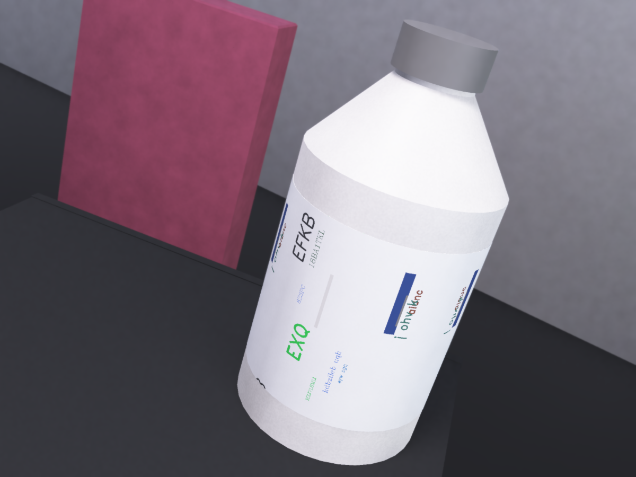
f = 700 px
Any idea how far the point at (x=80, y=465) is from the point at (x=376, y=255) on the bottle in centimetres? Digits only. 10.7
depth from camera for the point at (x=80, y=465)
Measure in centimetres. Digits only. 20.8
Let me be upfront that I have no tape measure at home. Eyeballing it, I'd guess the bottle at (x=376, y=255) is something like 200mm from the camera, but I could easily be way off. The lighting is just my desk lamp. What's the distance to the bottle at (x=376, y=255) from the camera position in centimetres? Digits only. 20.6
